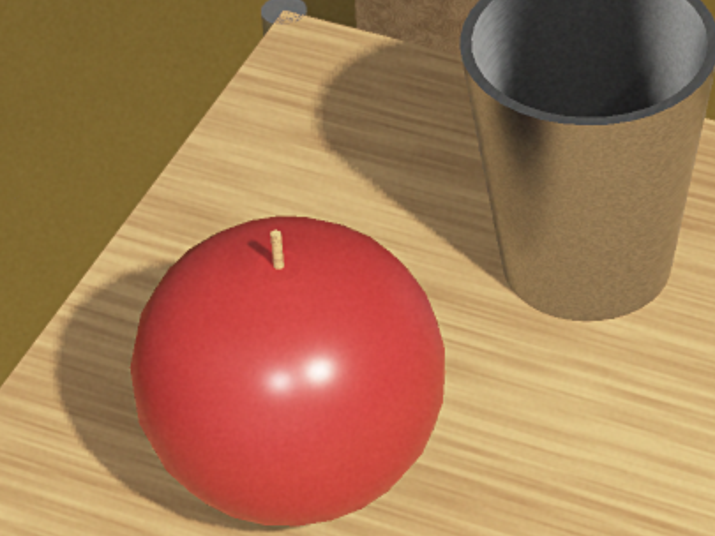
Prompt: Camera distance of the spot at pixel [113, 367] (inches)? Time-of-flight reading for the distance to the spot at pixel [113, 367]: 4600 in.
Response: About 30.2 in, going by the photo. Is 4600 in a typo?

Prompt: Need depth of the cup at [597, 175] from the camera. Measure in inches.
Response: Approx. 28.5 in.

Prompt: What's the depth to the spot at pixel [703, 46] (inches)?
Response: Approx. 29 in.

